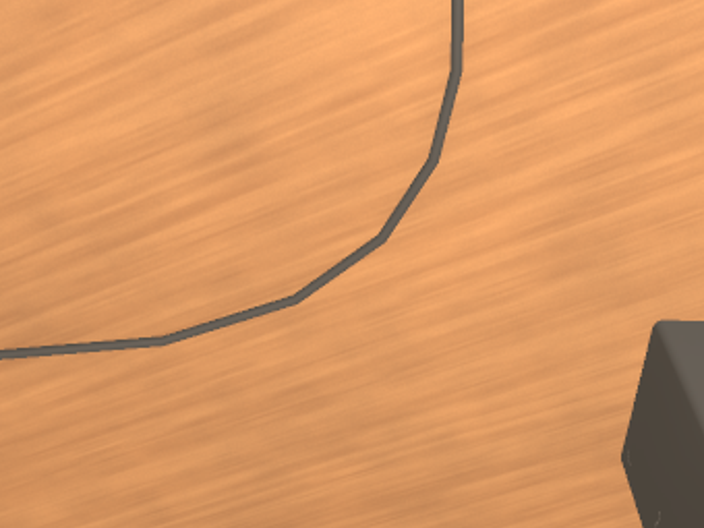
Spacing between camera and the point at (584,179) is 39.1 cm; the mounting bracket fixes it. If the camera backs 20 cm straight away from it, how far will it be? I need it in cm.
59.1 cm
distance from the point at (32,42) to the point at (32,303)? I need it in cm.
14 cm
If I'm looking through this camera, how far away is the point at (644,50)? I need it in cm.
35.7 cm
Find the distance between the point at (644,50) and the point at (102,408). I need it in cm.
34 cm
